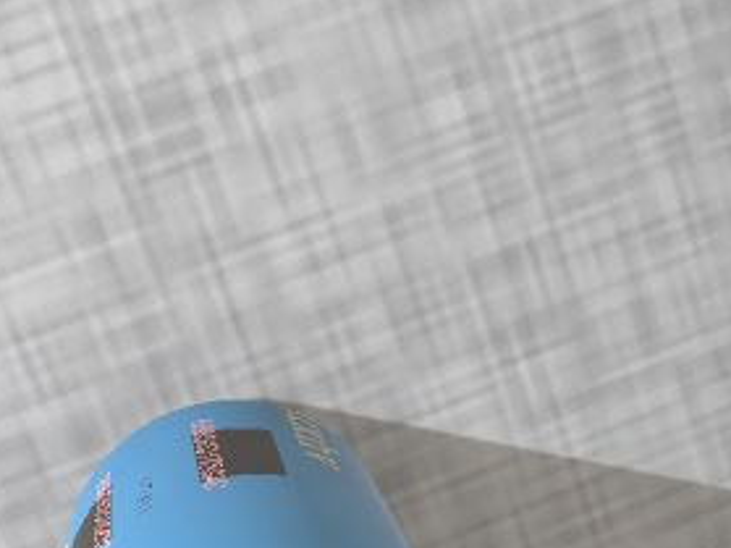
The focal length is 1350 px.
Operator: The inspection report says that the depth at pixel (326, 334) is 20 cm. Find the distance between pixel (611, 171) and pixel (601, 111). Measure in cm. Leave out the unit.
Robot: 0.9
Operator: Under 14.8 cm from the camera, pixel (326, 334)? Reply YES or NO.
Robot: NO
